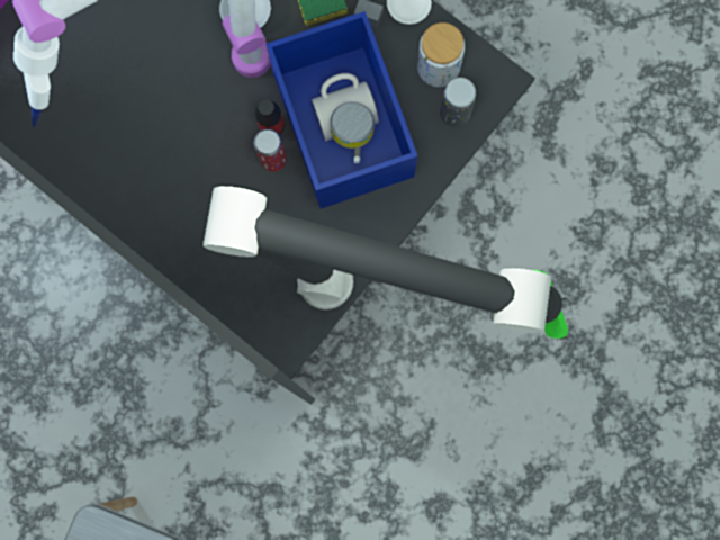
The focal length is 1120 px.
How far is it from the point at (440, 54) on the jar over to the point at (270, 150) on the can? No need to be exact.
They're about 0.4 m apart.

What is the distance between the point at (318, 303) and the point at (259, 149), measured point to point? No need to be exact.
Straight line: 0.3 m.

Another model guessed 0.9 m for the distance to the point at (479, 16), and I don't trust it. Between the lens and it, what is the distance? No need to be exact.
Somewhere near 3.2 m.

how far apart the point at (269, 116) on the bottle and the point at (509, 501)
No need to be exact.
I get 1.3 m.

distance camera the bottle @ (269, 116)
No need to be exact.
It's about 2.2 m away.

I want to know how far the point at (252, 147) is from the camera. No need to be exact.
I'd estimate 2.3 m.

